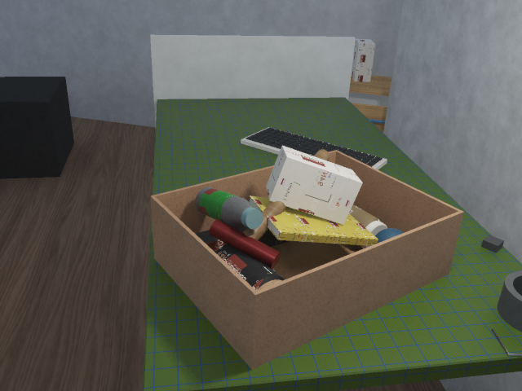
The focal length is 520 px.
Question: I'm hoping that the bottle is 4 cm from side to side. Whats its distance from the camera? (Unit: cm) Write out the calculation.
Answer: Real size ≈ 4.2 cm
Edges: (224, 222), (234, 196)
Size in the image = √((234 − 224)² + (222 − 196)²) = 28 px
Depth = focal length × real size ÷ size in the image = 520 × 4.2 ÷ 28 = 78.0 cm
